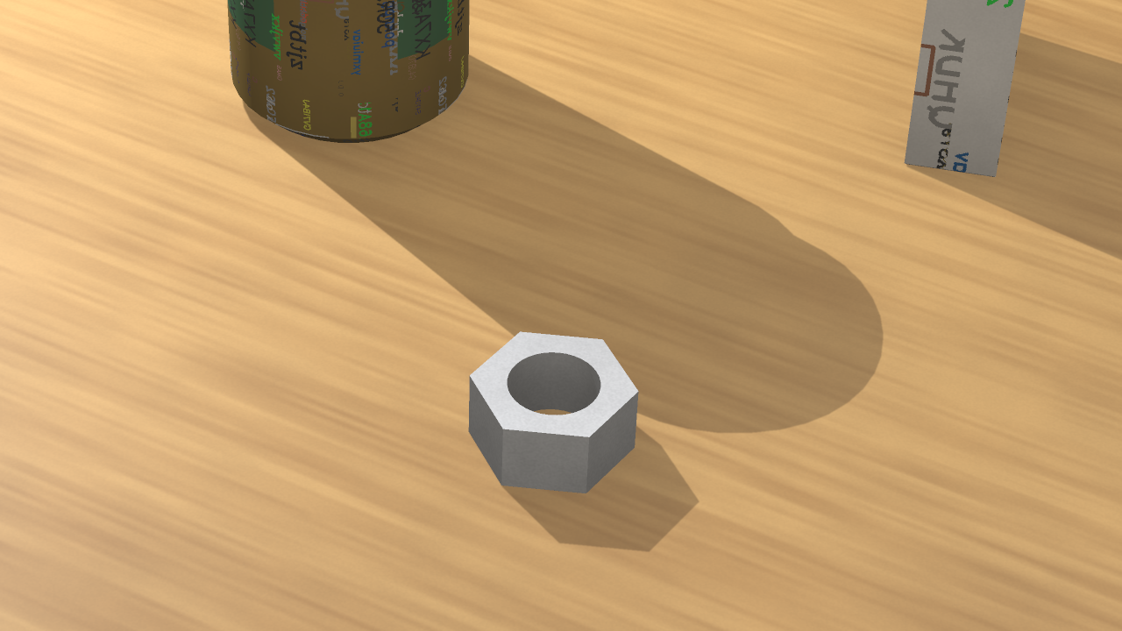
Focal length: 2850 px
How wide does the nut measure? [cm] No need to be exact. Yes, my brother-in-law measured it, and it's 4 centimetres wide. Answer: 4
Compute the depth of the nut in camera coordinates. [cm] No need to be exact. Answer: 67
